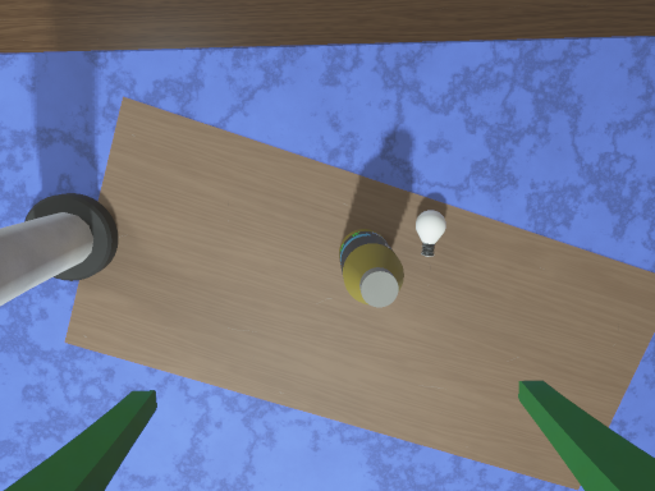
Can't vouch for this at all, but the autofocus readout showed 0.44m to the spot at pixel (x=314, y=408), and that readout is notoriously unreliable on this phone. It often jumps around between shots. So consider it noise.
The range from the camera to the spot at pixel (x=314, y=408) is 0.549m.
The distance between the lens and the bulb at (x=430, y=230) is 0.481m.
